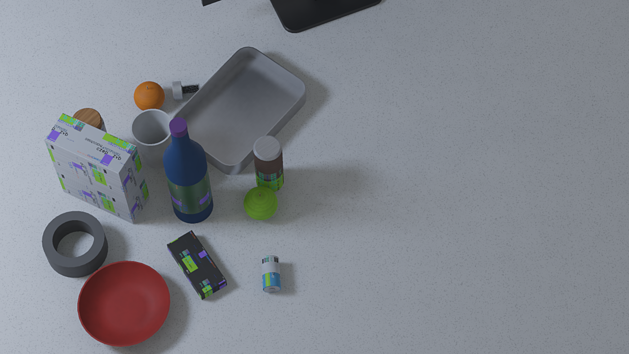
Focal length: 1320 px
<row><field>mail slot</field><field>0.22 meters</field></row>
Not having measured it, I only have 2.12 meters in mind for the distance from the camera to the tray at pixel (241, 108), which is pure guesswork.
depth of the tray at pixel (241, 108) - 2.58 meters
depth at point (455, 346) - 2.35 meters
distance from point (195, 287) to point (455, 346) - 0.48 meters
